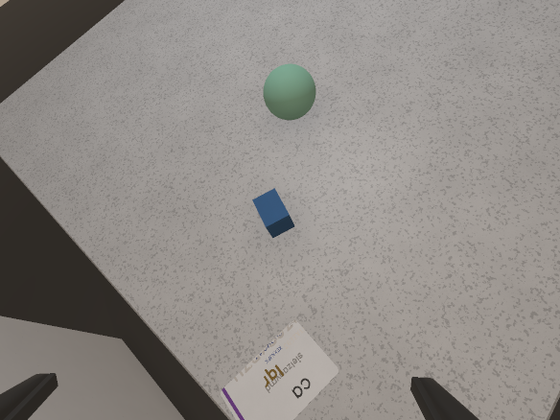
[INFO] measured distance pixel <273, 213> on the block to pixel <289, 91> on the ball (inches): 5
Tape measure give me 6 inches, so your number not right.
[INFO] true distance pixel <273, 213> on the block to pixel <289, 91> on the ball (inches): 6
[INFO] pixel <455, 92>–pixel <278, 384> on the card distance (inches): 15
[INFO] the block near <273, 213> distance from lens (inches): 13
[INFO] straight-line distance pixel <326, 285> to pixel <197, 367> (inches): 6
